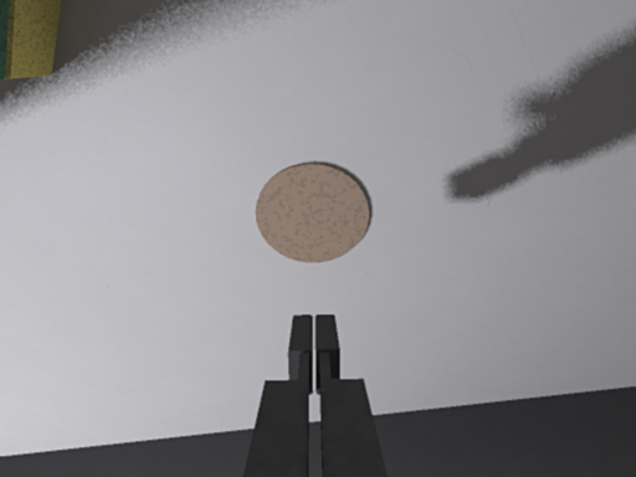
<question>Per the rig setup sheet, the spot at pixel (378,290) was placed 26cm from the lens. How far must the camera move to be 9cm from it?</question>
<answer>17cm.</answer>
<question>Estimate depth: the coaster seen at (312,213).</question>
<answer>Approximately 20.9cm.</answer>
